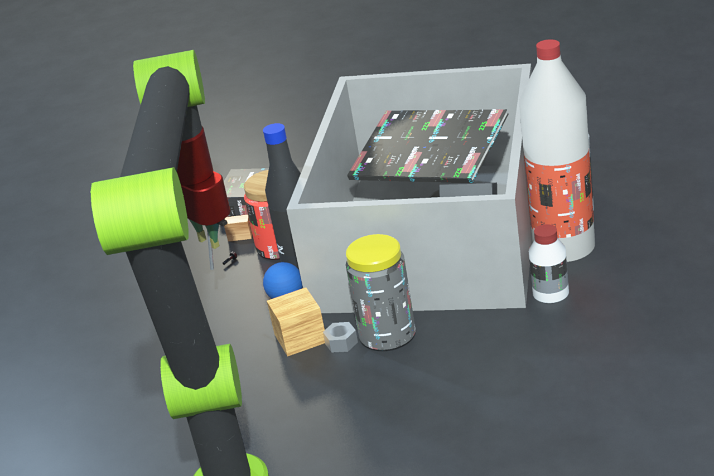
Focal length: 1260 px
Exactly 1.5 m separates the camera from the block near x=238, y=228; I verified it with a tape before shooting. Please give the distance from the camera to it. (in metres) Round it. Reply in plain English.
The depth is 1.5 m.
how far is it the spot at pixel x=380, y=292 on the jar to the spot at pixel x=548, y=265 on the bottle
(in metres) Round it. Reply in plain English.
Straight line: 0.2 m.
